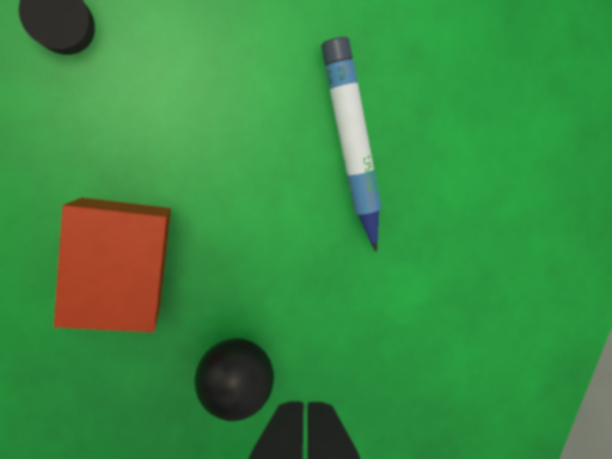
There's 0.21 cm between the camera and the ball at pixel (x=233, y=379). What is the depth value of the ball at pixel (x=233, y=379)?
It looks closer to 0.207 meters, so I'd double-check that 0.21 cm.
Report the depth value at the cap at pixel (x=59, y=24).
0.187 meters.
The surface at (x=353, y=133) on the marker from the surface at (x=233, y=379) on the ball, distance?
0.132 meters.
